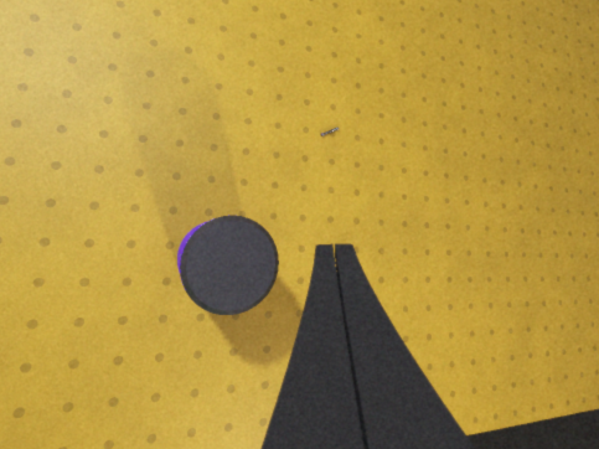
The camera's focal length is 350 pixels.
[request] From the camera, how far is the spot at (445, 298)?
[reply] I'd say 47.2 centimeters.
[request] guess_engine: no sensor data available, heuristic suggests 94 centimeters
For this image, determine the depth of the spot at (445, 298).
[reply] Approximately 47.2 centimeters.
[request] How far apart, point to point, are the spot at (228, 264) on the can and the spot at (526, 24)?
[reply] Estimated: 63.4 centimeters.
